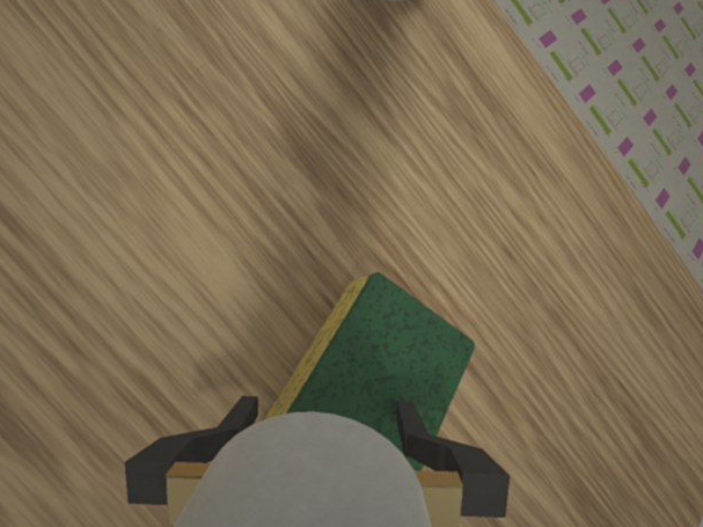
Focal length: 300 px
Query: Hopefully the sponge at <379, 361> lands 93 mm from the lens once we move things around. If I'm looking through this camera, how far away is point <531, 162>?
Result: Approx. 256 mm
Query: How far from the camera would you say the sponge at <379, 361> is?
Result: Approx. 143 mm
